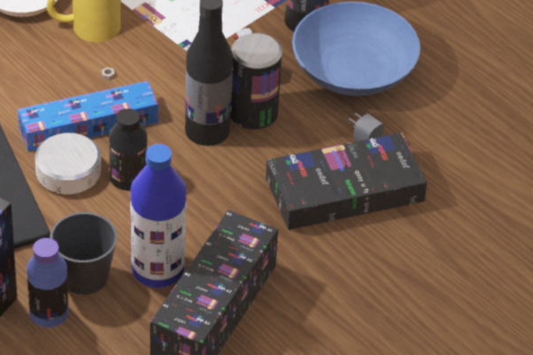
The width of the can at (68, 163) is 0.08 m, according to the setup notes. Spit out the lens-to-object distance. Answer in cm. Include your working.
True size ≈ 8.0 cm (as stated)
Edges: (36, 163), (100, 163)
Size in pixels = 100 - 36 = 64 px
Focal length ≈ 2140 px
Distance from the camera = focal length * true size / size in pixels = 2140 * 8.0 / 64 = 267.5 cm
